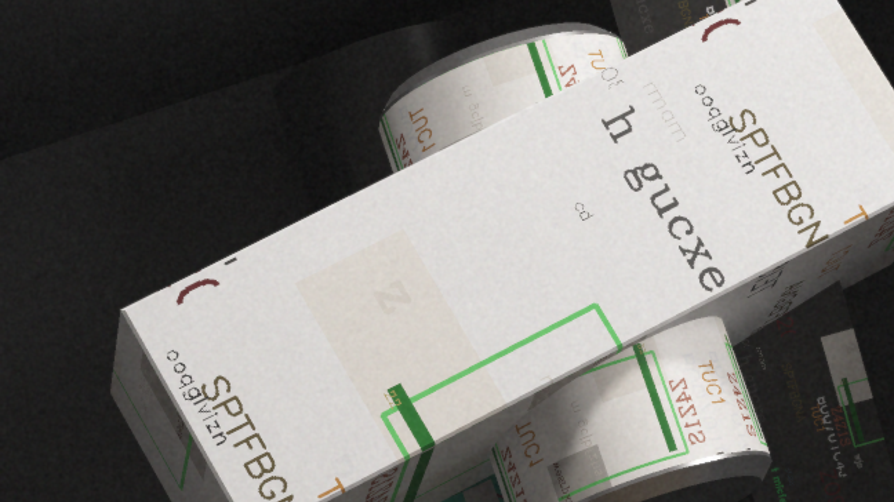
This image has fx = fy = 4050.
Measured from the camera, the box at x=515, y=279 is 38.5 inches away.
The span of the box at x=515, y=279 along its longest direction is 8.1 inches.
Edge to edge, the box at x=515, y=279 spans 2.6 inches.
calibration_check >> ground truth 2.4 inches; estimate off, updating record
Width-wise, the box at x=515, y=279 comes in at 2.4 inches.
